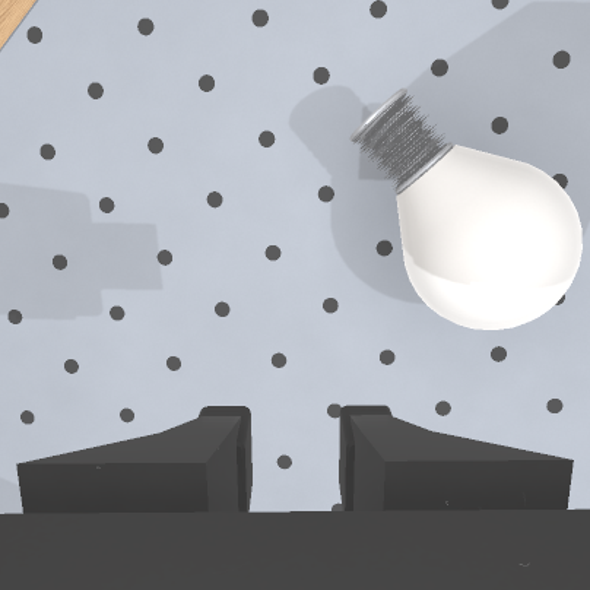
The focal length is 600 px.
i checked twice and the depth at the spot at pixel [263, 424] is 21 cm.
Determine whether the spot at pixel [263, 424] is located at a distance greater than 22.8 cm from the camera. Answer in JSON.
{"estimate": false}
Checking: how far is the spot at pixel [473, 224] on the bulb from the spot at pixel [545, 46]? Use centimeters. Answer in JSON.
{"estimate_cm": 7.6}
